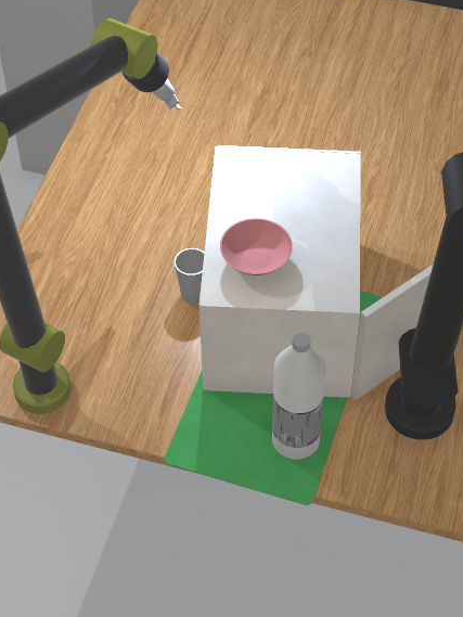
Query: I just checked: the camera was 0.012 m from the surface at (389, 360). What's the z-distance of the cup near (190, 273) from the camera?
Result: Looks like 2.59 m.
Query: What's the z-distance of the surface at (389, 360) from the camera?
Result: Roughly 2.42 m. The 0.012 m figure must have the wrong number or unit.
